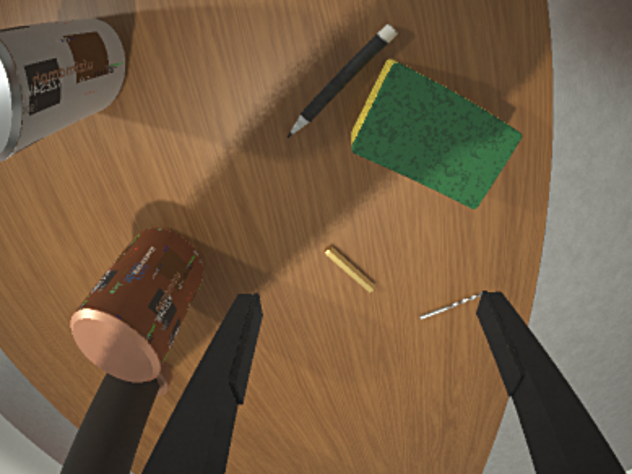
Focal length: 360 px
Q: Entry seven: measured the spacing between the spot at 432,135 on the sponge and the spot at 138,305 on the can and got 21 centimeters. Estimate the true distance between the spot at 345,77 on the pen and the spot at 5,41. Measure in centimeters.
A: 19.5
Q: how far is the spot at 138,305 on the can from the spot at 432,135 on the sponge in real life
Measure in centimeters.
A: 21
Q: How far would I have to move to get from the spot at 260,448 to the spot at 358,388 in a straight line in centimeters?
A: 24.1
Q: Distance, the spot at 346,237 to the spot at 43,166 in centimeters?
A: 28.5
